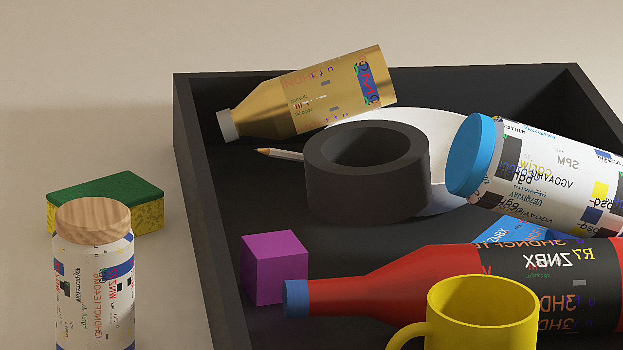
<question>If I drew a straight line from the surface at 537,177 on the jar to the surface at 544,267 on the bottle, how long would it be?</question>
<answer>7 centimetres</answer>
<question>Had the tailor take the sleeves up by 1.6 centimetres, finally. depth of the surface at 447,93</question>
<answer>183 centimetres</answer>
